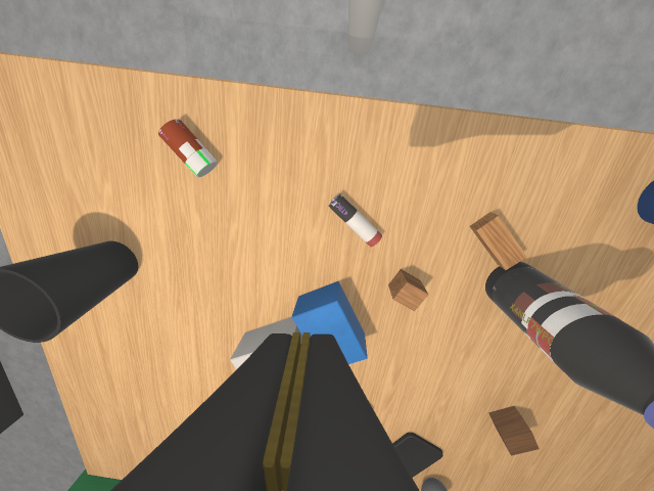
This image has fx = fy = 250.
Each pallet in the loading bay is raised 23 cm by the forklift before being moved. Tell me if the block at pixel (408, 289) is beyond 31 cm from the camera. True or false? false
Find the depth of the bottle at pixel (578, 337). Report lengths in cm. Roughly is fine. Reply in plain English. Maybe 18 cm.
